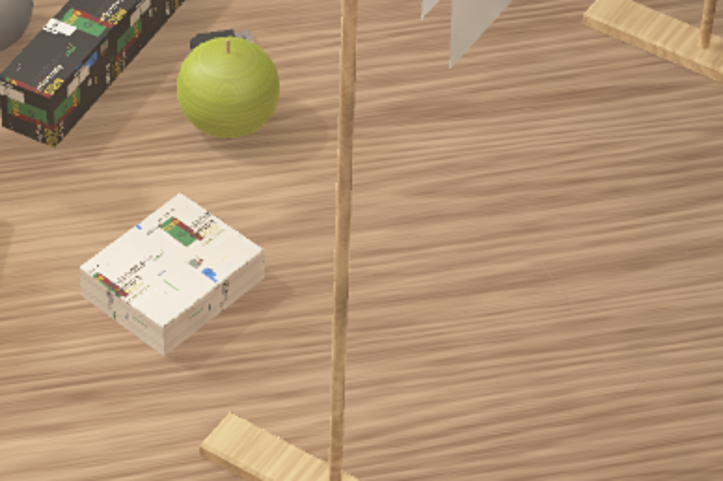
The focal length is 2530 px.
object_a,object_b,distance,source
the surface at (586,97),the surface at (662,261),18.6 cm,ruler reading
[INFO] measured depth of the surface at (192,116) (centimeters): 197.5
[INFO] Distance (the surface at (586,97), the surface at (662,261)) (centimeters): 18.6
